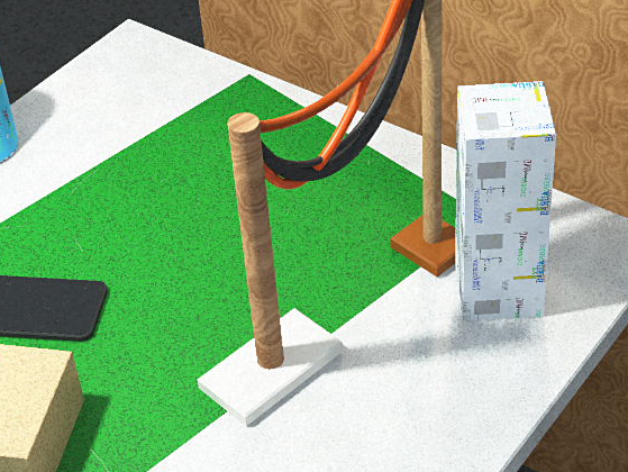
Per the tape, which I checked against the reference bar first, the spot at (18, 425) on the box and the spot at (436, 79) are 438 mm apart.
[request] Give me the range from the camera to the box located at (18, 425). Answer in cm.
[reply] 112.3 centimetres.
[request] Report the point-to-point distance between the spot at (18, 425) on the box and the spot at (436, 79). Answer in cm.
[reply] 43.8 centimetres.
